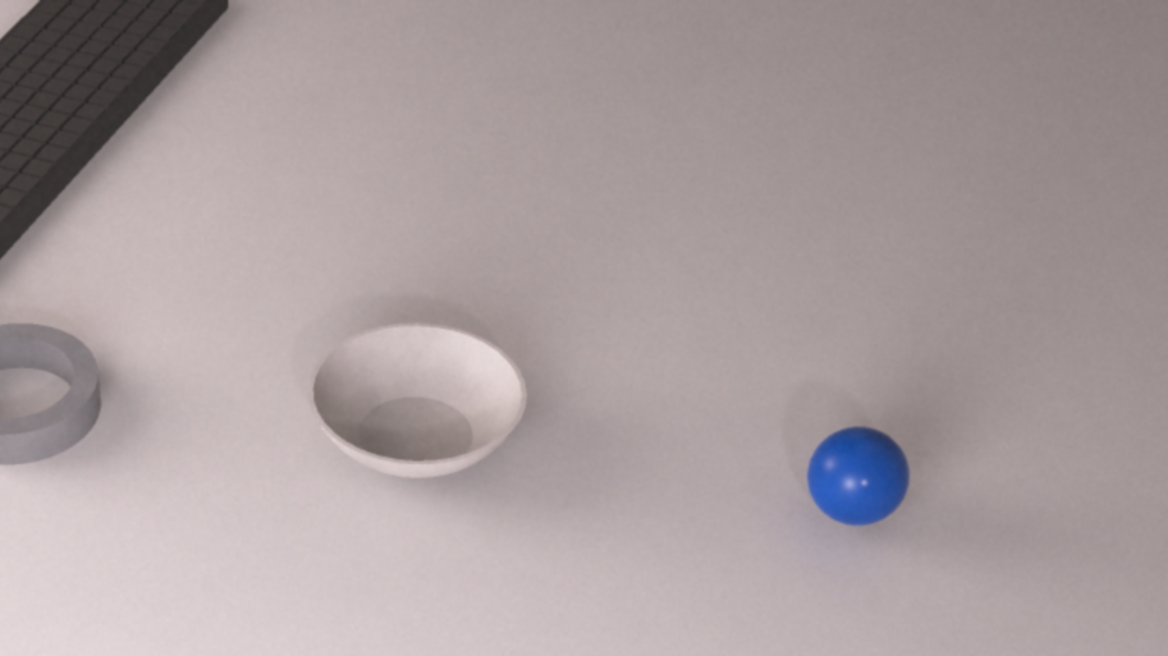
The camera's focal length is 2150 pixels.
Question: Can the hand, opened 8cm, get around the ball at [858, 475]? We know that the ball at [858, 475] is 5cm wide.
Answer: Yes.

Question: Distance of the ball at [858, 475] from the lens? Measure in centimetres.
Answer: Approx. 109cm.

